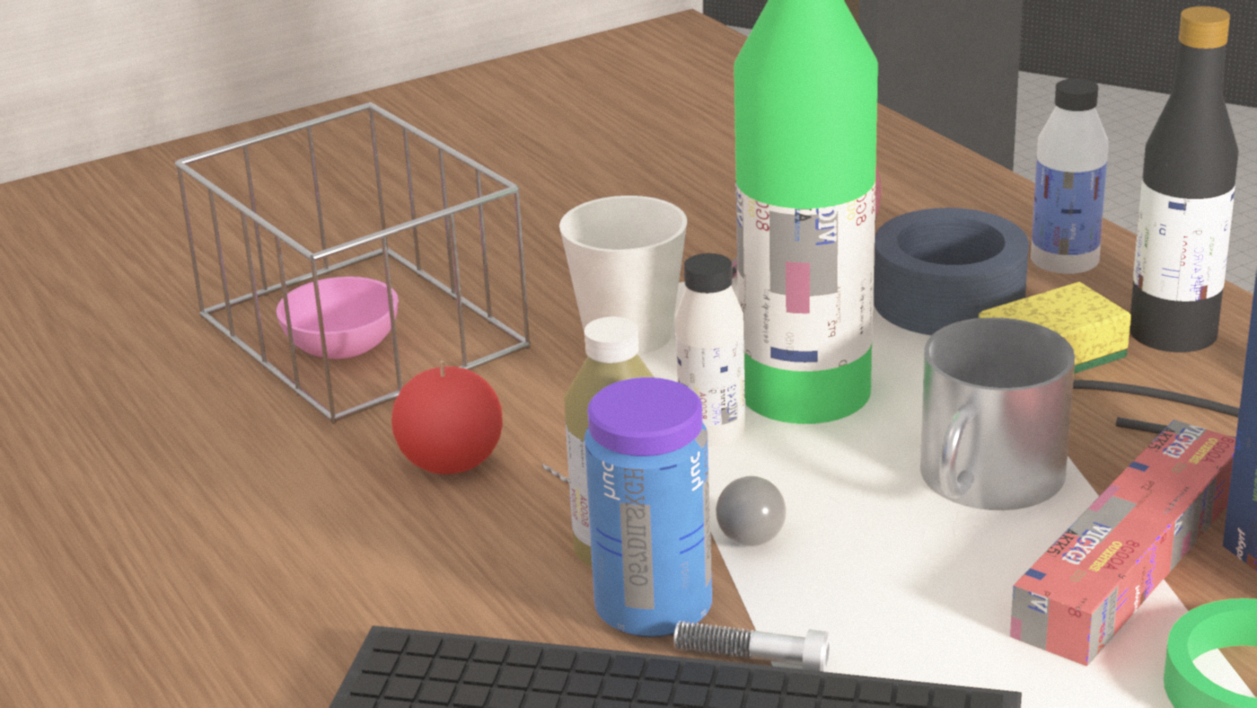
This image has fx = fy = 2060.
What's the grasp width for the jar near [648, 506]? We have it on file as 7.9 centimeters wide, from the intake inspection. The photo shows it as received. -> 7.9 centimeters
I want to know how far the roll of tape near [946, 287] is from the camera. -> roughly 172.2 centimeters
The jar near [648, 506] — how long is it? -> roughly 17.6 centimeters
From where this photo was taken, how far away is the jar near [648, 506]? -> roughly 133.8 centimeters
